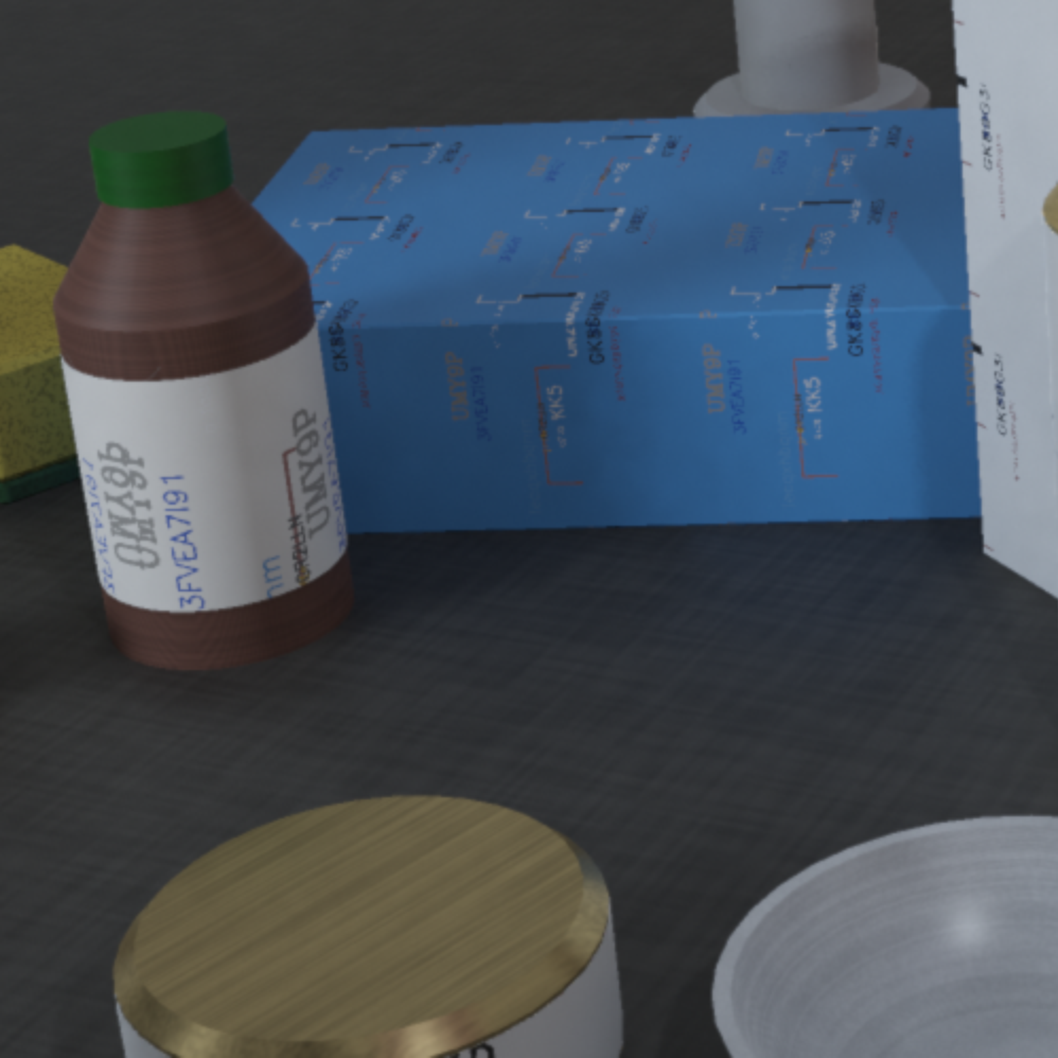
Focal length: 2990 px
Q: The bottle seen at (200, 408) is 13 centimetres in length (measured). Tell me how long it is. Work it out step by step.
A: Actual size = 13.0 cm (from the question)
There's nothing to calculate: the length is 13.0 cm.
